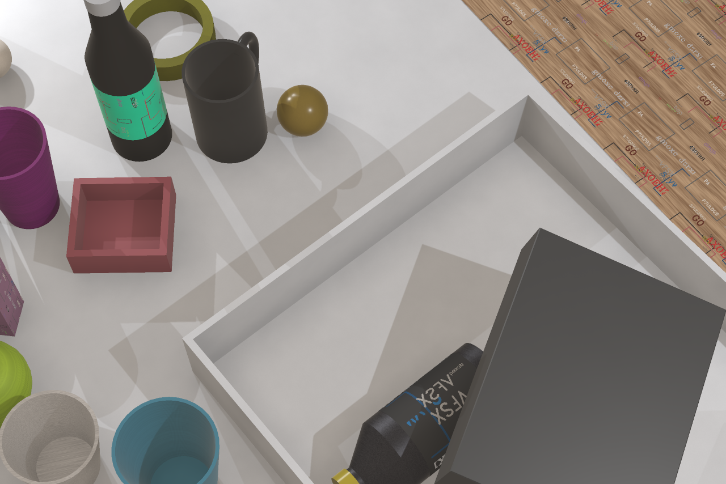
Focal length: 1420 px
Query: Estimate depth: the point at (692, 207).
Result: around 2302 mm
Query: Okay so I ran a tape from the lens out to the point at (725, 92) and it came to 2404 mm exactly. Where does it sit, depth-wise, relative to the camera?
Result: 2404 mm
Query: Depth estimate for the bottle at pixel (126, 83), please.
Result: around 1263 mm
